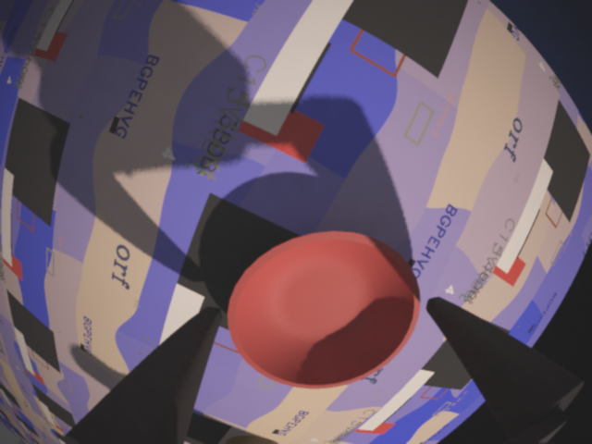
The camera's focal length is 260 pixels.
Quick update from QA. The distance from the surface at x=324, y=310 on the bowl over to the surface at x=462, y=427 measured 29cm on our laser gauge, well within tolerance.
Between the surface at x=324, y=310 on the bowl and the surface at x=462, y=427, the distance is 29cm.
